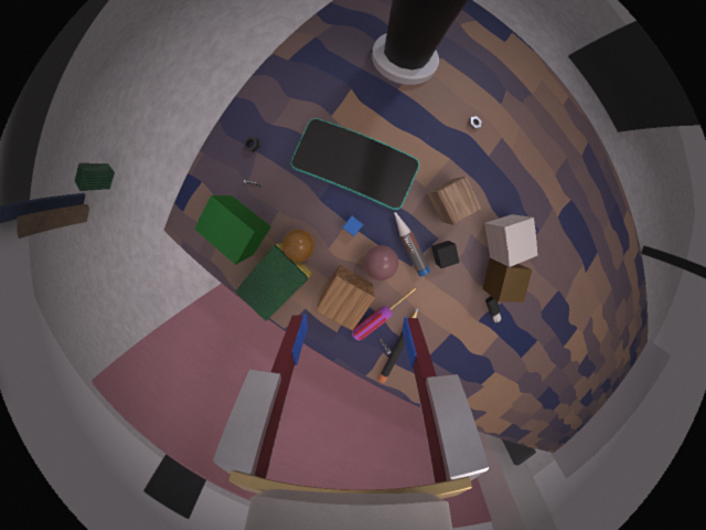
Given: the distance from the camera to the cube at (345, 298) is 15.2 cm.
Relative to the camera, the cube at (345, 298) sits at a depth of 15.2 cm.
